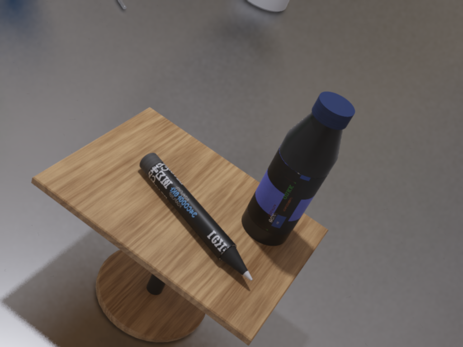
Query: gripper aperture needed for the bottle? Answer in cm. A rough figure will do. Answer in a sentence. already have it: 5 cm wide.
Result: The answer is 5 cm.
